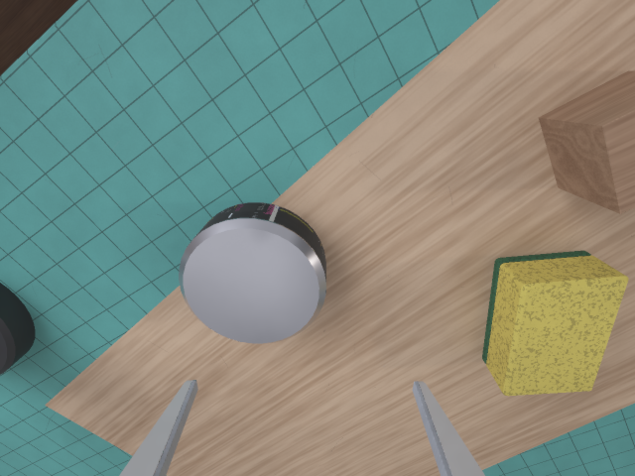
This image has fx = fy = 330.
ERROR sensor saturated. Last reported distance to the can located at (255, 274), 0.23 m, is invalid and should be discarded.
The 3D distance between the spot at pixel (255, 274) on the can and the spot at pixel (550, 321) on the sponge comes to 0.173 m.
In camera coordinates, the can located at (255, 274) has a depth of 0.179 m.
